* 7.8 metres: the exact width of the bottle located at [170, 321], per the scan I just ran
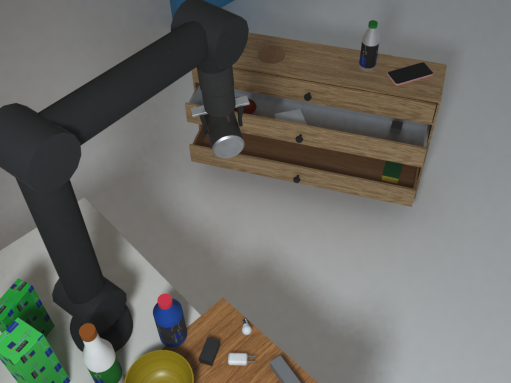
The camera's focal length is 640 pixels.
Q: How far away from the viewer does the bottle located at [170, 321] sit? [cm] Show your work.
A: 7.8 metres can't be right, so I'll go by the picture.
True size ~ 5.8 cm
Endpoints: (156, 323), (183, 316)
Apparent size = sqrt((183 - 156)**2 + (323 - 316)**2) = 28 px
Distance from the camera = focal length * true size / apparent size = 640 * 5.8 / 28 = 132.6 cm
